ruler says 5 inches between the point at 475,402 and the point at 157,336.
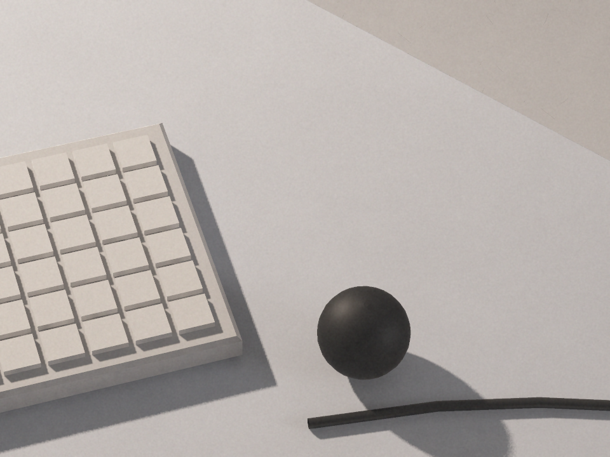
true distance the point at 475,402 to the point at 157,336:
5 inches
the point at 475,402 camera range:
35 inches
